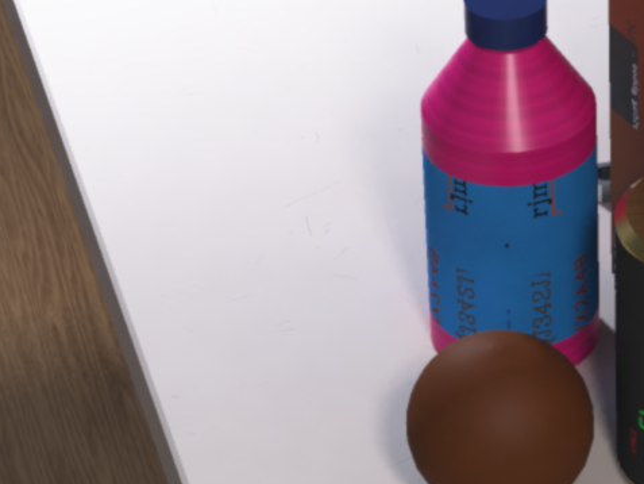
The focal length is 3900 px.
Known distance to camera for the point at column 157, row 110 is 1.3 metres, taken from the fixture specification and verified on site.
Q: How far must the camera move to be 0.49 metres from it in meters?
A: 0.81 metres
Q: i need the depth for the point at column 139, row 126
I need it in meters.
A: 1.29 metres
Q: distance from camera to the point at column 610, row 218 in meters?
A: 1.2 metres
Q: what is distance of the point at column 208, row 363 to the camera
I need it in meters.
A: 1.18 metres
